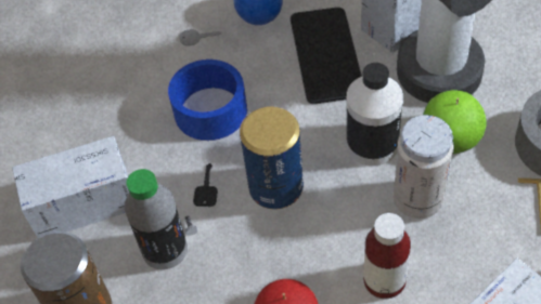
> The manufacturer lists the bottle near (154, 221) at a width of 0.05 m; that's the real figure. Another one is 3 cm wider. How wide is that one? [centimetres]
8 cm
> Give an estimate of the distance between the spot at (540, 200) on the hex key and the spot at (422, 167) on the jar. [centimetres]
18.4 cm
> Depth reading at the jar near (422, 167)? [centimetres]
93.7 cm
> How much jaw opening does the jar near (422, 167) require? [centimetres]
5.6 cm
